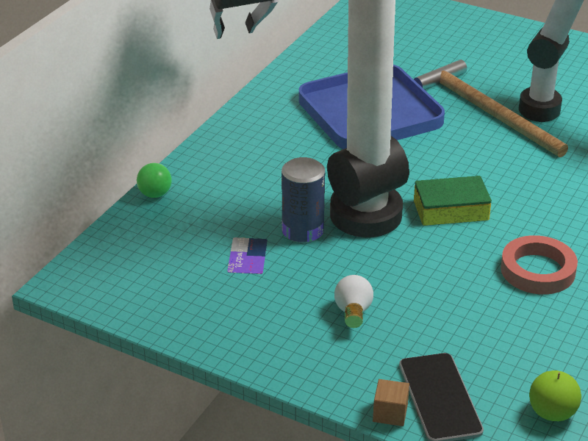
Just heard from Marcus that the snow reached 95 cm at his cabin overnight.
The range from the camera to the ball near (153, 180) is 205 cm.
